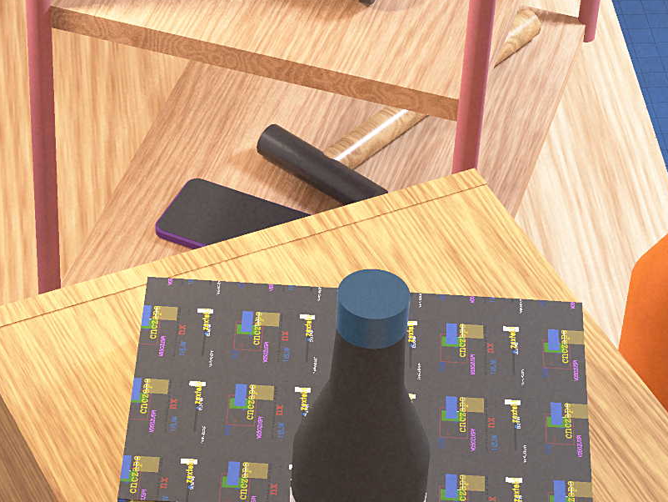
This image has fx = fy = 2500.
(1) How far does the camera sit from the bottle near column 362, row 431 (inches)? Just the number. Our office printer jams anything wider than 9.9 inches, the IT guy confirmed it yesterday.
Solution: 41.6
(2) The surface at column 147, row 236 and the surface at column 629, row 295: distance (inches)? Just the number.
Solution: 18.1
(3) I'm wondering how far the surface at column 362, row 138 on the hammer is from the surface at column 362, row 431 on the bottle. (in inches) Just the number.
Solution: 34.7
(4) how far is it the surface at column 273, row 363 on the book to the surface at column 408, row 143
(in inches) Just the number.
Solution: 27.9
